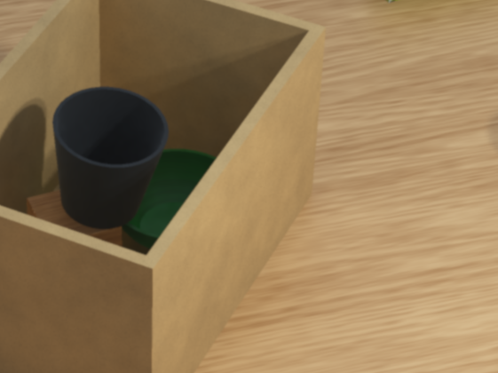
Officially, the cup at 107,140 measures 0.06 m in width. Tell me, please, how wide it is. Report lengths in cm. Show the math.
Real size ≈ 6.0 cm (from the question)
There's nothing to calculate: the width is 6.0 cm.
